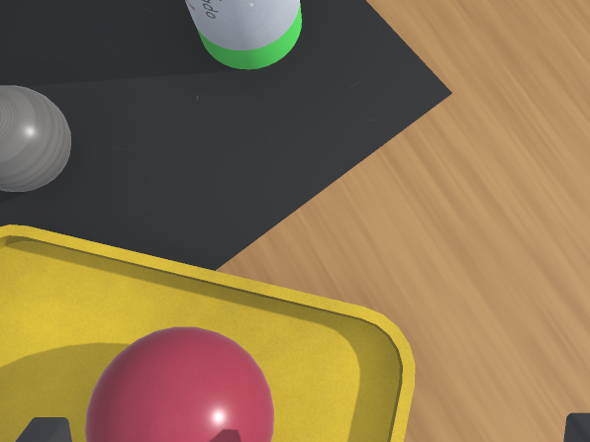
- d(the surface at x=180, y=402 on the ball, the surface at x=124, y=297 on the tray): 8 cm
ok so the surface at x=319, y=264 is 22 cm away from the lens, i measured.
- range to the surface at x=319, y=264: 22 cm
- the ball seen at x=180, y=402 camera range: 15 cm
